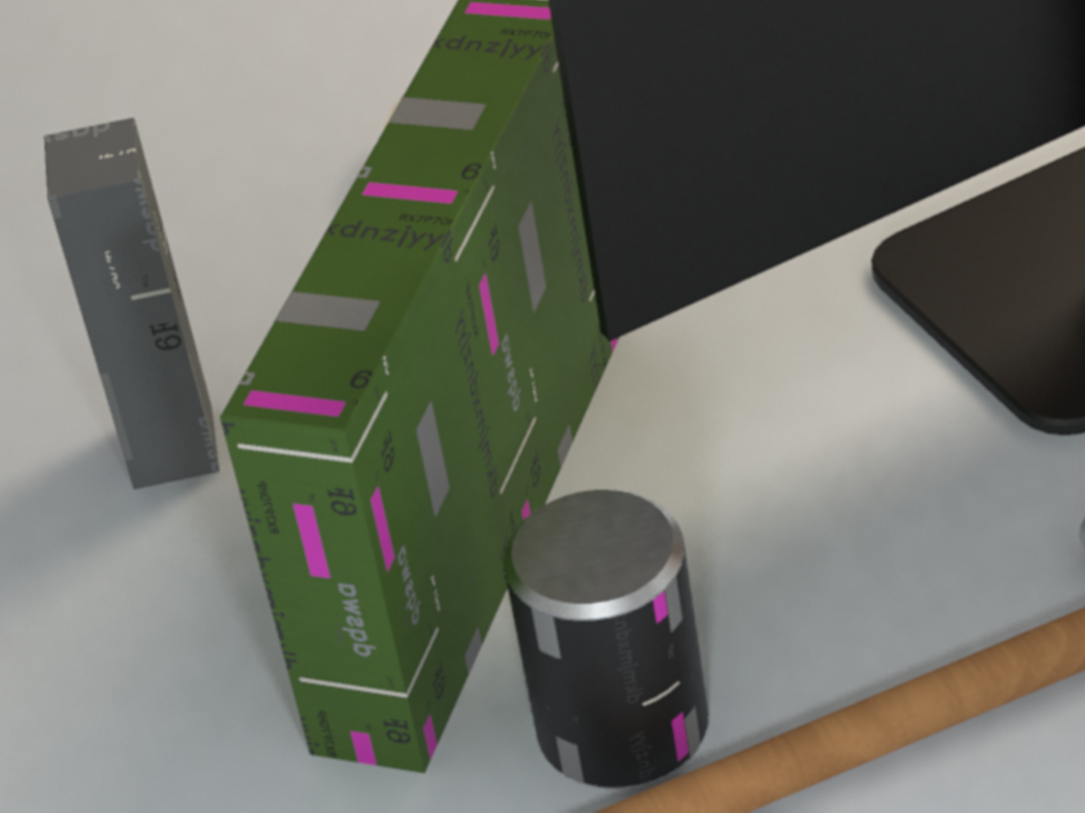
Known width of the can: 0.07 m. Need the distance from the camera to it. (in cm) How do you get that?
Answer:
True size = 7.0 cm (given)
Edge pixels: (520, 651), (696, 626)
Size in the image = sqrt((696 - 520)**2 + (651 - 626)**2) = 178 px
Focal length ~ 3090 px
Depth = focal length * true size / size in the image = 3090 * 7.0 / 178 = 121.5 cm
